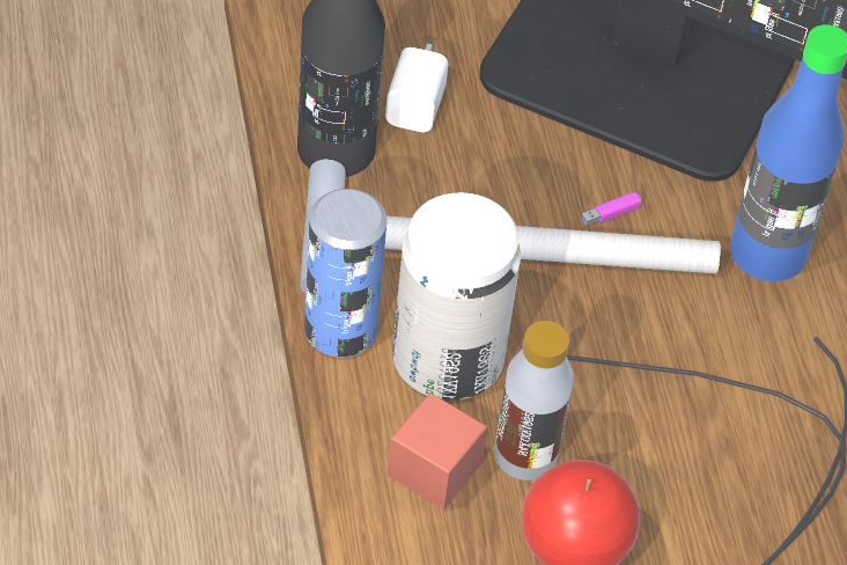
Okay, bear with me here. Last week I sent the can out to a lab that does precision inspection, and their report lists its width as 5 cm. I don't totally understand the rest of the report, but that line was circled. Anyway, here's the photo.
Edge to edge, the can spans 5 cm.
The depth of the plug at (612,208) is 186 cm.
